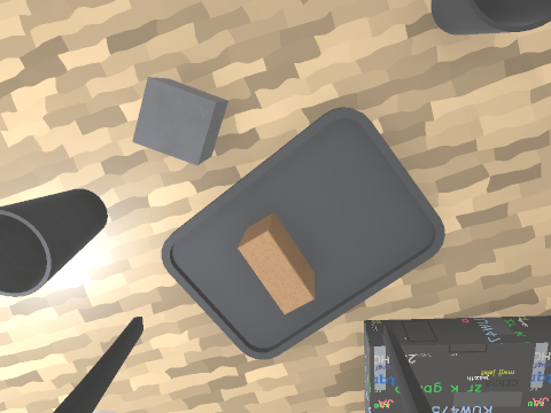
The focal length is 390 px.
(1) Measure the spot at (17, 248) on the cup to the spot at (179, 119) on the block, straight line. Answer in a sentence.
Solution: In the real scene, the spot at (17, 248) on the cup and the spot at (179, 119) on the block are separated by 17 centimetres, point to point.
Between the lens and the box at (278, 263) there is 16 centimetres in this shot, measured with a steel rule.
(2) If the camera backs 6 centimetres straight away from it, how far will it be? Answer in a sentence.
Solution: Going by the figure you gave, it's 22 centimetres.
